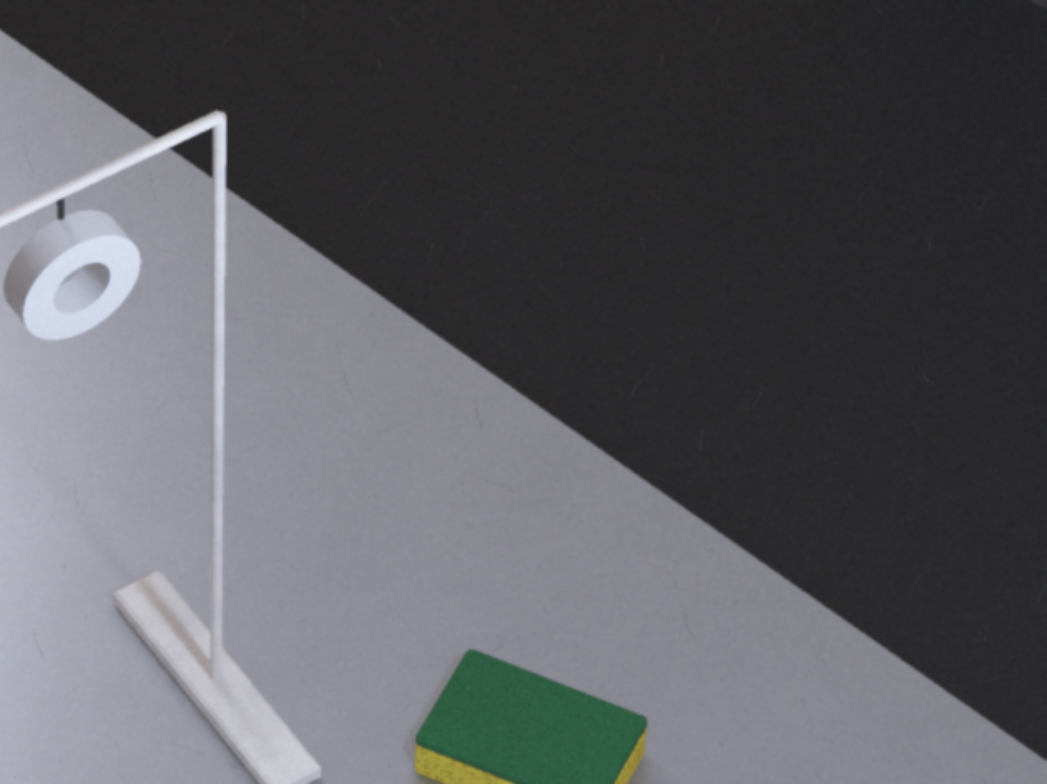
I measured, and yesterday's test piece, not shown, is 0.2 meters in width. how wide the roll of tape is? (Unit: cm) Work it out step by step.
Depth ~ 293.6 cm
Edge pixels: (20, 316), (123, 233)
Size in pixels = sqrt((123 - 20)**2 + (316 - 233)**2) = 132 px
Focal length ~ 6140 px
True size = depth * size in pixels / focal length = 293.6 * 132 / 6140 = 6.3 cm
